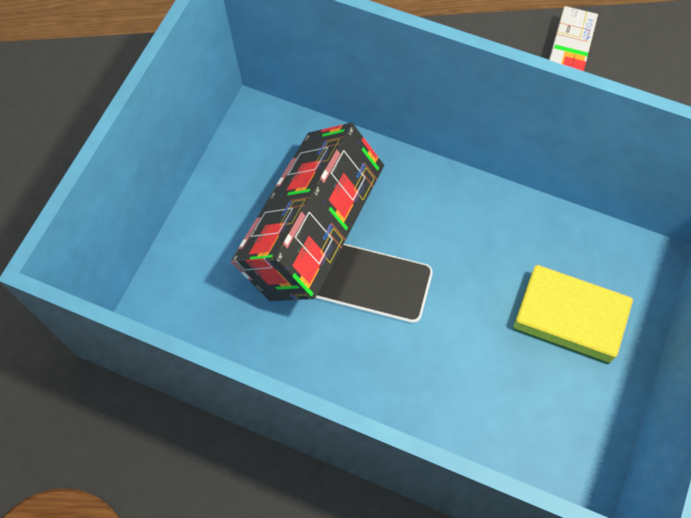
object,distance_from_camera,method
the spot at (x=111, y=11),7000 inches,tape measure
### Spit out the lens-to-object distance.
I think there's been a mix-up: it looks like 88.7 inches, not 7000 inches.

